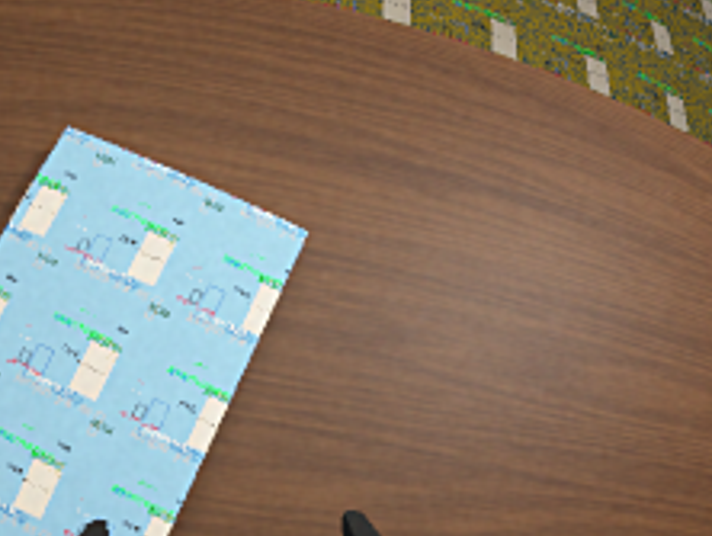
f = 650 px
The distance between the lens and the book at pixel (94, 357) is 27.1 centimetres.
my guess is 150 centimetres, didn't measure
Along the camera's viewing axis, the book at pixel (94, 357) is 27.1 centimetres out.
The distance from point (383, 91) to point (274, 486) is 23.7 centimetres.
